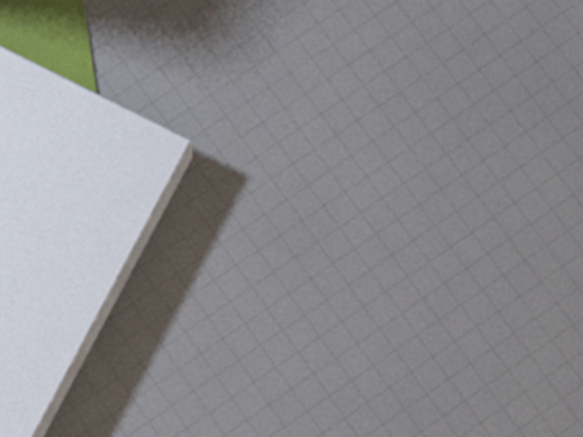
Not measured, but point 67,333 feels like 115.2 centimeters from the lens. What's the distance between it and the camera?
109 centimeters.
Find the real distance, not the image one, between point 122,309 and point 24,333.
5.6 centimeters.
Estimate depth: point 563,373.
112.6 centimeters.
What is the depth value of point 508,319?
113.1 centimeters.
